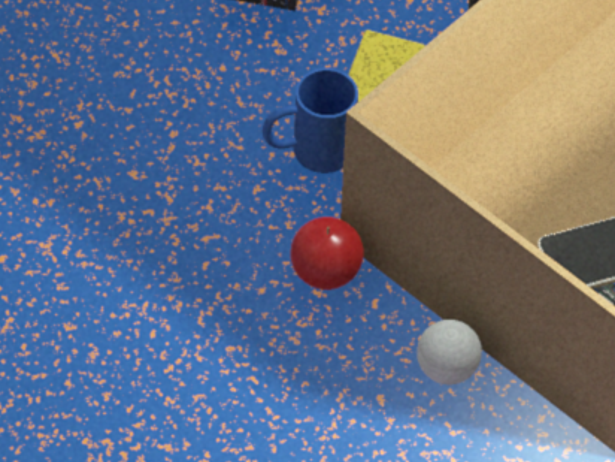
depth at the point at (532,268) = 4.5 meters
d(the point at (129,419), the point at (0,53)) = 0.5 meters
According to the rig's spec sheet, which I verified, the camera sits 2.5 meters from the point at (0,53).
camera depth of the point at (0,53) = 2.5 meters
